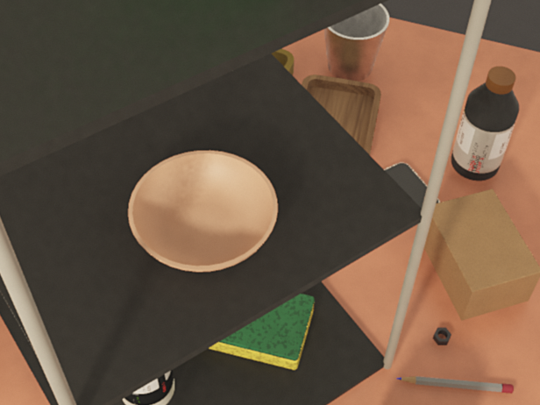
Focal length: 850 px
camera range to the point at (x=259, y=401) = 82.7 cm
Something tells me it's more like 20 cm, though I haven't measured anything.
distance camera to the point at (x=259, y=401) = 82.7 cm
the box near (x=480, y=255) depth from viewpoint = 87 cm
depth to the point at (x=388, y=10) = 257.2 cm
